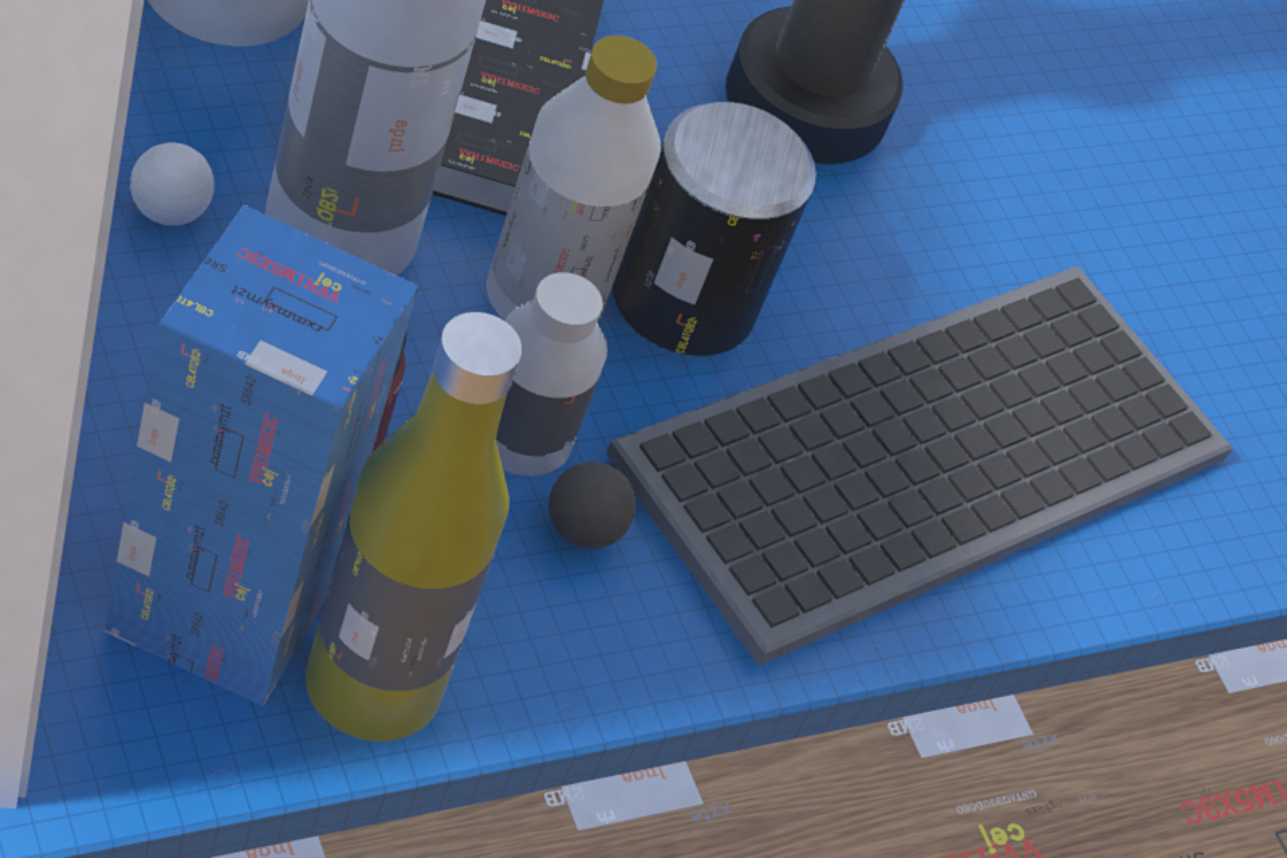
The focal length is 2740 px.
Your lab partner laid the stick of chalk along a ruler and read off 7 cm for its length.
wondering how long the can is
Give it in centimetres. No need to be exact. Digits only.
13
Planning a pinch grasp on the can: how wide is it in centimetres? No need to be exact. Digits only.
7
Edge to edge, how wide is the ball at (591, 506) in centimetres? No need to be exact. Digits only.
4
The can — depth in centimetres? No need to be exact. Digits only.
127
